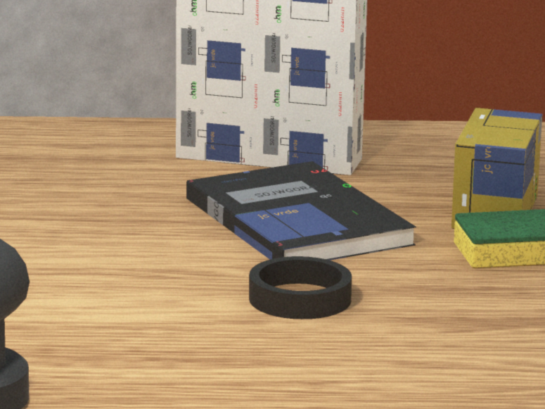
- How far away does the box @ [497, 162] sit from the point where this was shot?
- 226 centimetres.
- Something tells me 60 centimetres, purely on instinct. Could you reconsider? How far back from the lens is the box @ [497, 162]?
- 226 centimetres.
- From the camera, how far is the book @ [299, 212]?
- 227 centimetres.
